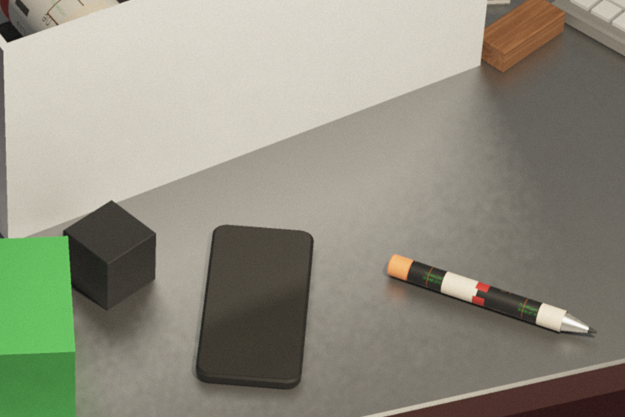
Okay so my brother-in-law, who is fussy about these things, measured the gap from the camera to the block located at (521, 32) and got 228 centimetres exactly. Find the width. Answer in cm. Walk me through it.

Depth = 228.0 cm (given)
Edge pixels: (507, 13), (533, 50)
Size in the image = sqrt((533 - 507)**2 + (50 - 13)**2) = 45 px
Focal length ~ 3170 px
True size = depth * size in the image / focal length = 228.0 * 45 / 3170 = 3.2 cm
